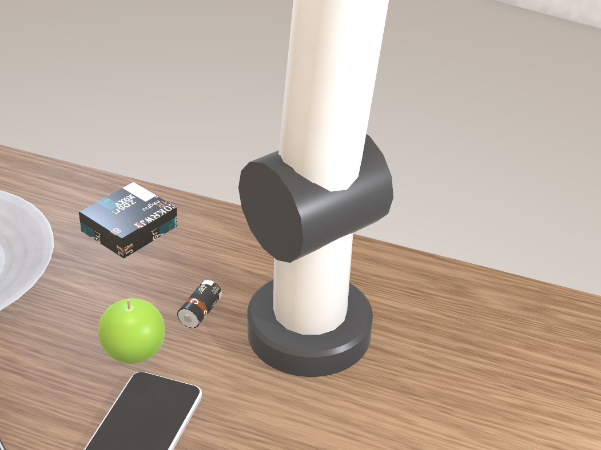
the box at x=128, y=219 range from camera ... 109.6 cm.
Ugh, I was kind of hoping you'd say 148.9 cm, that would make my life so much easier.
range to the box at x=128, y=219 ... 109.6 cm.
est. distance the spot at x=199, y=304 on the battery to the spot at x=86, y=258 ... 17 cm.
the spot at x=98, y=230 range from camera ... 109.3 cm.
